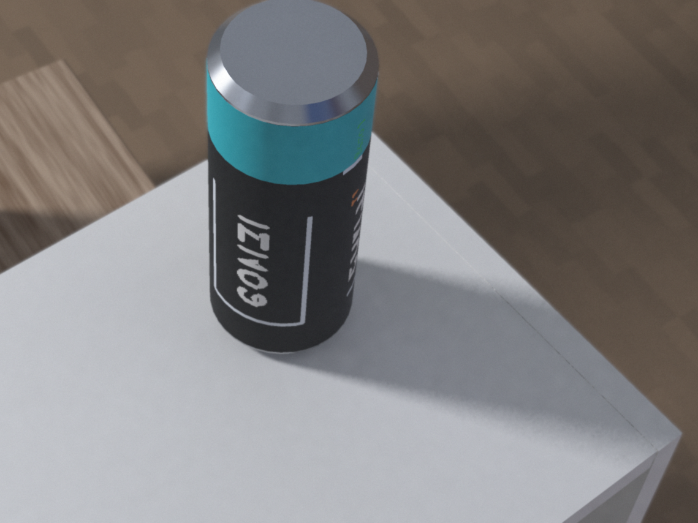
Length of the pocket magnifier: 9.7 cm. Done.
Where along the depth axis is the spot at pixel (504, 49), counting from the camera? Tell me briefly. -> Estimated at 205.8 cm.
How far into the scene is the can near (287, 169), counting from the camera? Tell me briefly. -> Depth: 48.4 cm.
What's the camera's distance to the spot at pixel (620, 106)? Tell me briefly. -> Around 201.1 cm.
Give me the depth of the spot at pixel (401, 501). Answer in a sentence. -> The depth is 54.1 cm.
